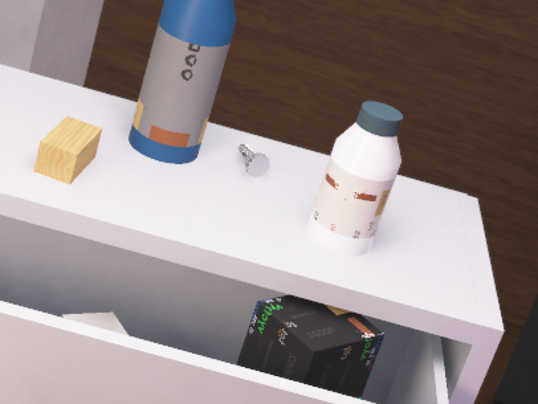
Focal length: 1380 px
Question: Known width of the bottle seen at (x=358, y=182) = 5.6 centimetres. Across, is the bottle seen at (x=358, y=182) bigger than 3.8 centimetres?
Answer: yes

